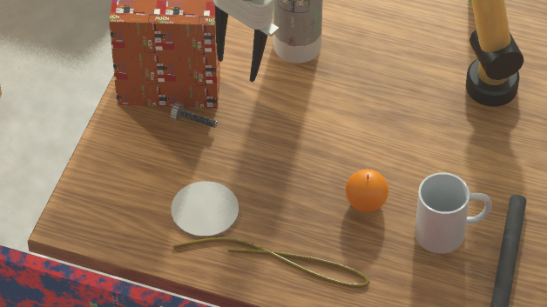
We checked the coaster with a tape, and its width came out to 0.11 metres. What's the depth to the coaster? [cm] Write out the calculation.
Physical size ≈ 11.0 cm (given)
Opposite edges: (172, 209), (238, 209)
Size in the image = 238 − 172 = 66 px
Focal length ≈ 1920 px
Depth = focal length × physical size / size in the image = 1920 × 11.0 / 66 = 320.0 cm
